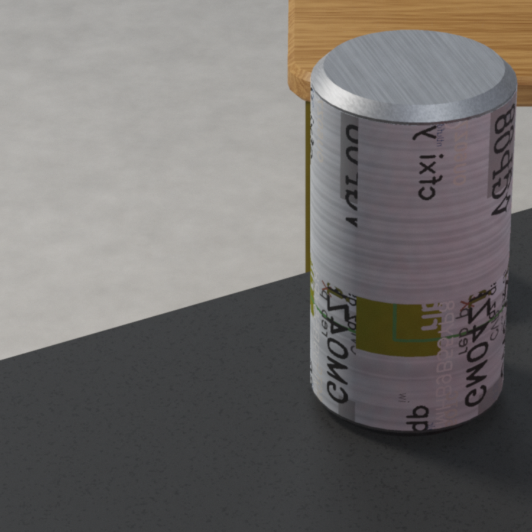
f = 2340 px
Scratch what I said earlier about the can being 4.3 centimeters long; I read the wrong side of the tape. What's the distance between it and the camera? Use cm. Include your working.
Real size ≈ 13.4 cm
Opposite edges: (413, 29), (413, 435)
Size in pixels = 435 - 29 = 406 px
Depth = focal length * real size / size in pixels = 2340 * 13.4 / 406 = 77.2 cm
